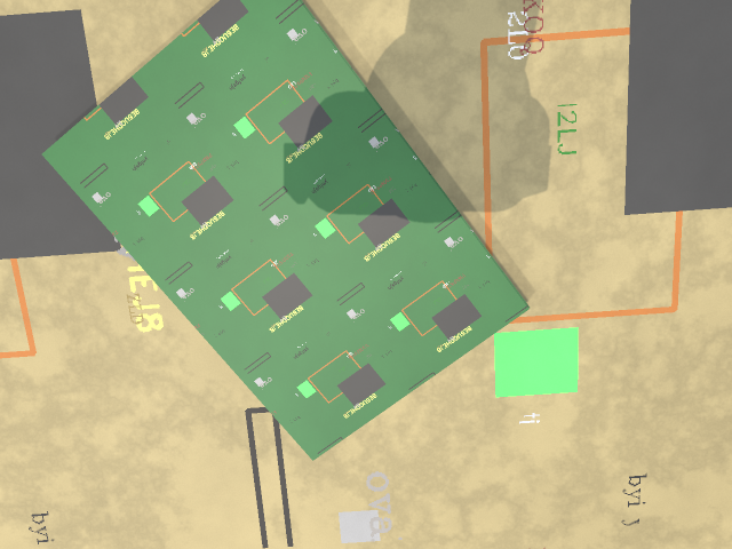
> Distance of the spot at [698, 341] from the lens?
38.6 cm
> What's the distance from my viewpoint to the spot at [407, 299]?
36.8 cm
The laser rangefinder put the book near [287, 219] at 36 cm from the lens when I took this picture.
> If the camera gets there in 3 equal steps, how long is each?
12 cm
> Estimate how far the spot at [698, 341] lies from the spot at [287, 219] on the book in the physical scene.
24.4 cm
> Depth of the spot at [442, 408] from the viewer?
40 cm
